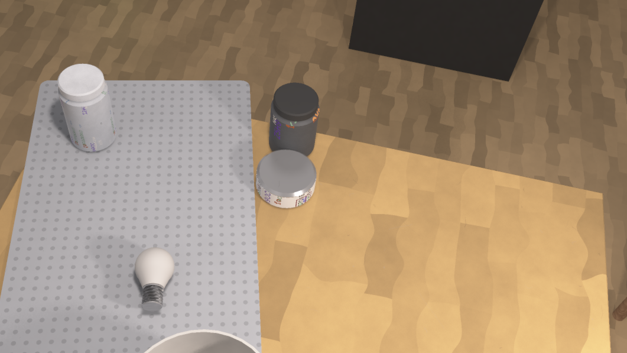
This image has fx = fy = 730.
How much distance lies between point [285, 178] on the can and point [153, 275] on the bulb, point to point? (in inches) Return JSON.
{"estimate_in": 9.1}
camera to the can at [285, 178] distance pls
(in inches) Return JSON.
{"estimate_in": 40.1}
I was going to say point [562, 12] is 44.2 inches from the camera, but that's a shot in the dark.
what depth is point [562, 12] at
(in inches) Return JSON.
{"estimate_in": 92.7}
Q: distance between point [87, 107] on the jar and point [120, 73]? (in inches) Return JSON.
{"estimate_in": 43}
